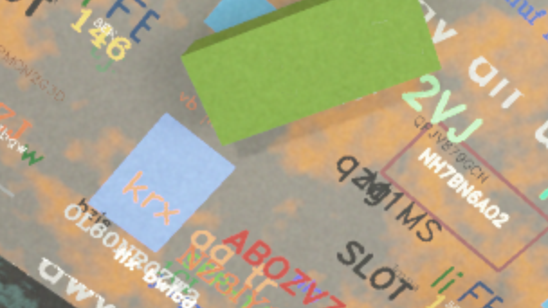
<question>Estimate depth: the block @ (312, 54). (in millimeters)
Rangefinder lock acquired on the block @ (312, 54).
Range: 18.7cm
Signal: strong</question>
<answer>187</answer>
